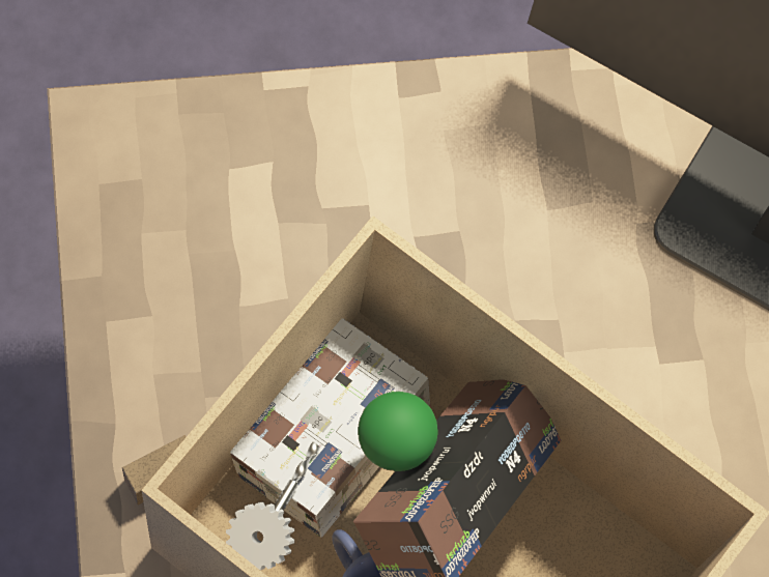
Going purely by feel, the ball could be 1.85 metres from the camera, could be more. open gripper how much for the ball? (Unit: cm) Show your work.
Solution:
Depth ≈ 176.3 cm
Edge pixels: (358, 431), (436, 431)
Size in the image = 436 − 358 = 78 px
Focal length ≈ 2140 px
True size = depth × size in the image / focal length = 176.3 × 78 / 2140 = 6.4 cm
